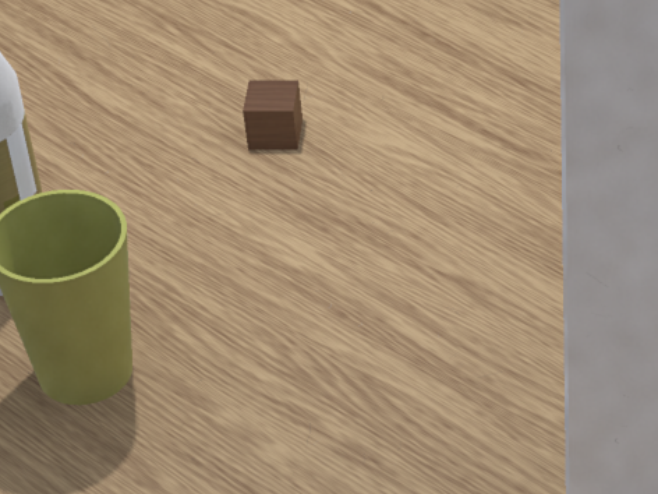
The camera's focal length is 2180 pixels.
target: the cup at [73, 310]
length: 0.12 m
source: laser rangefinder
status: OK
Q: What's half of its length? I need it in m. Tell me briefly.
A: It works out to 0.06 m.
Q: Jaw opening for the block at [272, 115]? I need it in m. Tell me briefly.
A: 0.04 m wide.
